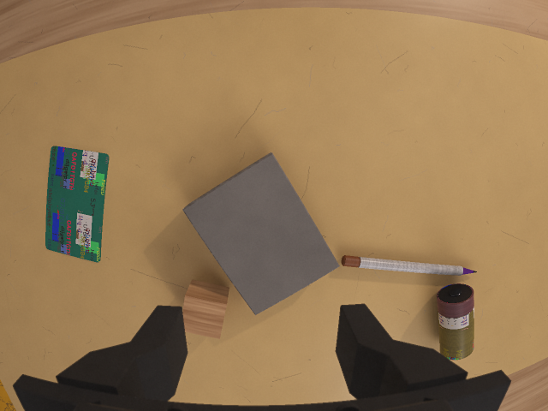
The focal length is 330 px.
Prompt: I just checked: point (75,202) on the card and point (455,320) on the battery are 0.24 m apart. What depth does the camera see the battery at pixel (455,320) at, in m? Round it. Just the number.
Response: 0.18

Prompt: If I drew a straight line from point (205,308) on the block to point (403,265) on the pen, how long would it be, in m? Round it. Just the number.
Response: 0.12

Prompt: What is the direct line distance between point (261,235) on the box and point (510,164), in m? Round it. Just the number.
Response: 0.17

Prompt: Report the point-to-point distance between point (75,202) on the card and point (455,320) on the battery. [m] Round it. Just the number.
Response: 0.24

